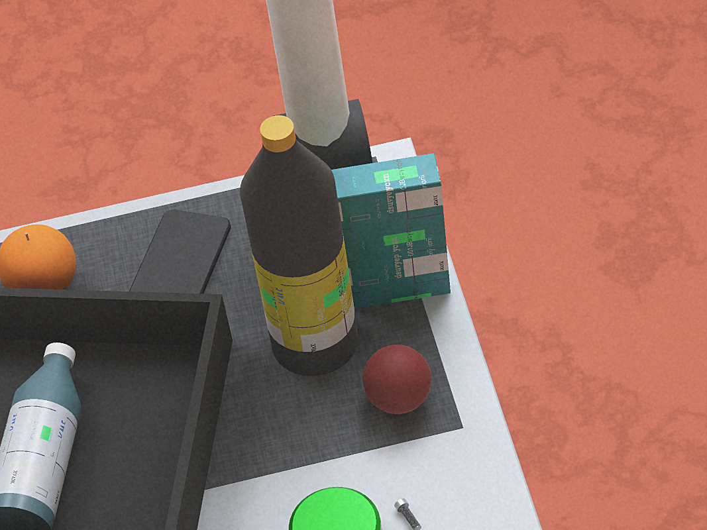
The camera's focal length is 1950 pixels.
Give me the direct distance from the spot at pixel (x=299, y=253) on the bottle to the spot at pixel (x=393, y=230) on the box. 0.5 feet
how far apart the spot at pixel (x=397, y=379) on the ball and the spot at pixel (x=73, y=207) 4.4 feet
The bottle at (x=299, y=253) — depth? 5.9 feet
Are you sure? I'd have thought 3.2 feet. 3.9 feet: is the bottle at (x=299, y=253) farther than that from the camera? yes
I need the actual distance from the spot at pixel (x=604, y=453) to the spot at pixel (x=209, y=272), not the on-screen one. 2.8 feet
